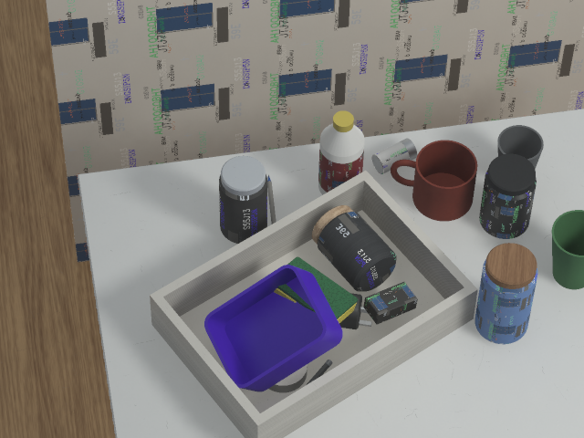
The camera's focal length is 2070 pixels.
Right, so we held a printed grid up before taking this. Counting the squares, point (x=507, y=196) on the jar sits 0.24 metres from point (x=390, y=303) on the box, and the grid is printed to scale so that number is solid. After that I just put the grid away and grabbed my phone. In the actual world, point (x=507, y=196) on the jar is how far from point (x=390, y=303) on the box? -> 0.24 metres.
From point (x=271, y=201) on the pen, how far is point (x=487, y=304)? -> Around 0.4 metres.
